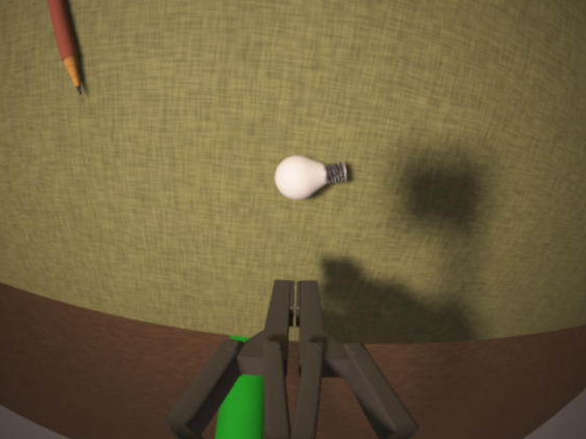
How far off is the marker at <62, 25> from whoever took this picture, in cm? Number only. 12
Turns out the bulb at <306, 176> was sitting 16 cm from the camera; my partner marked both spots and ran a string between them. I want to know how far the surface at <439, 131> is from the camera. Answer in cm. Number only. 17
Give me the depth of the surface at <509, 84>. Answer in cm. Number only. 15.1
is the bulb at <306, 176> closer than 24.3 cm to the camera yes
